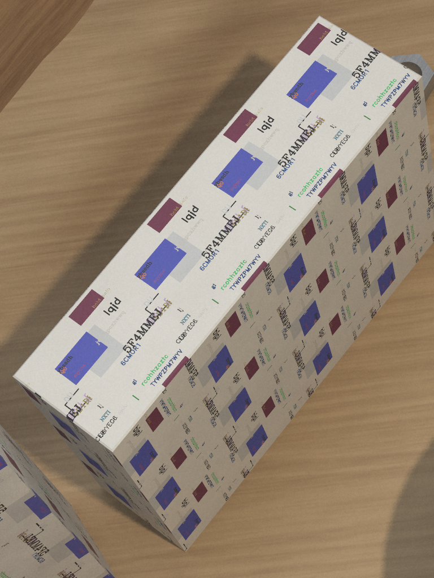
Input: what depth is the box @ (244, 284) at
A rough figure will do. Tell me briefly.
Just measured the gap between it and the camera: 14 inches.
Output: The distance between the lens and the box @ (244, 284) is 14 inches.
